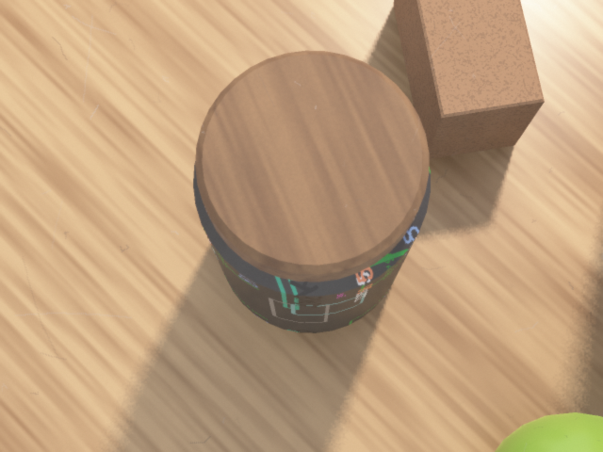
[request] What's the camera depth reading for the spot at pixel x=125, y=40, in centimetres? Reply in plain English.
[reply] Depth: 36.7 centimeters.
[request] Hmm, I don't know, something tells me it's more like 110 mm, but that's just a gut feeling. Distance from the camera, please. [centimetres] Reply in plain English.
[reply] About 36.7 centimeters.
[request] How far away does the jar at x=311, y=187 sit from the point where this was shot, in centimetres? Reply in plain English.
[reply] That's 24.2 centimeters.
